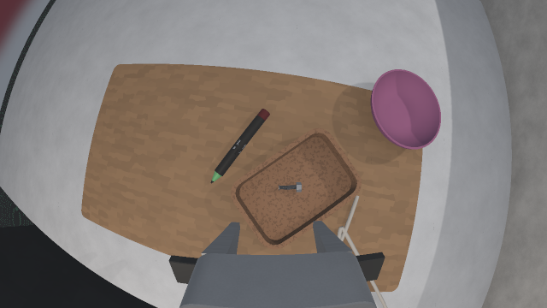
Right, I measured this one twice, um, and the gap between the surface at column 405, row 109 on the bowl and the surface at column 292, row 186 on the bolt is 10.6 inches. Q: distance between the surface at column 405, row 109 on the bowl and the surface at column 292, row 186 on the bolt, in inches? 10.6 inches
